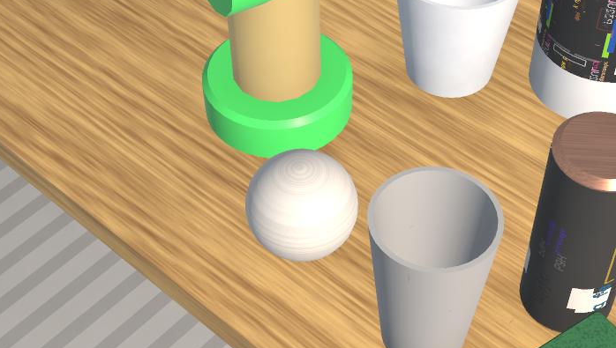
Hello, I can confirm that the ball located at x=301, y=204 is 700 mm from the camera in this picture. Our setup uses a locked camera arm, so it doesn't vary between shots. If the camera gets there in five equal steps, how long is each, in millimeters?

140 mm

